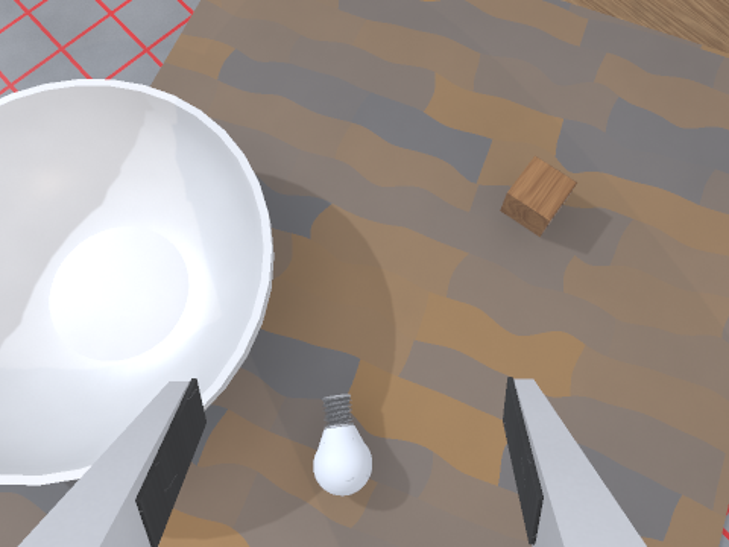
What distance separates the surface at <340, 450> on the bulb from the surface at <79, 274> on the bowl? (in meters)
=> 0.14 m
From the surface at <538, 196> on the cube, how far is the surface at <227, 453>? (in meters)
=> 0.165 m
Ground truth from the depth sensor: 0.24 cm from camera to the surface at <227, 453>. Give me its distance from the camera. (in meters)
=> About 0.241 m, going by the photo. Is 0.24 cm a typo?
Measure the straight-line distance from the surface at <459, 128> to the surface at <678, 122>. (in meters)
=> 0.104 m
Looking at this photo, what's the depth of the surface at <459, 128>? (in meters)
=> 0.273 m
